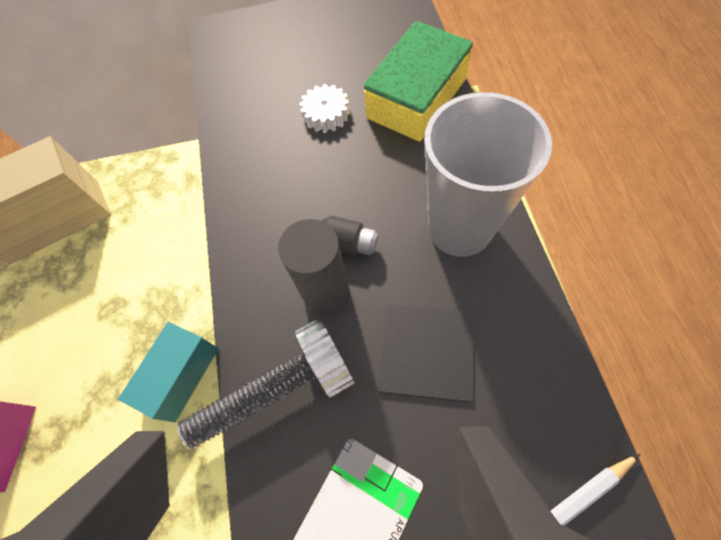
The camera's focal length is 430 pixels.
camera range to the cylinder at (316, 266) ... 9.5 inches.
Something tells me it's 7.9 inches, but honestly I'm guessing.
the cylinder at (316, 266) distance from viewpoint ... 9.5 inches.
